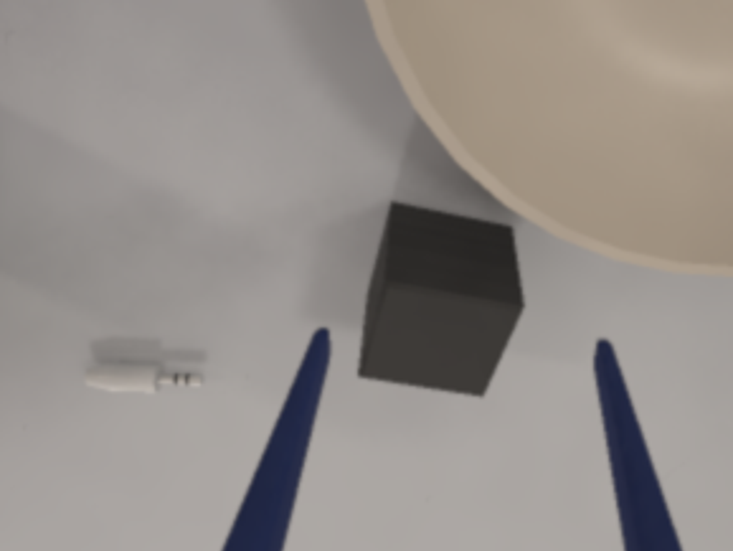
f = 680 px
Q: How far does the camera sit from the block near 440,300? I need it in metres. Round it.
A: Approximately 0.16 m.
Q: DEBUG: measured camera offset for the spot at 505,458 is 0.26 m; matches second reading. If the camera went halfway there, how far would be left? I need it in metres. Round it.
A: That would be 0.13 m.
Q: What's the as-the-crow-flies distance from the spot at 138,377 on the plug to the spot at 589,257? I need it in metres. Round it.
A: 0.15 m
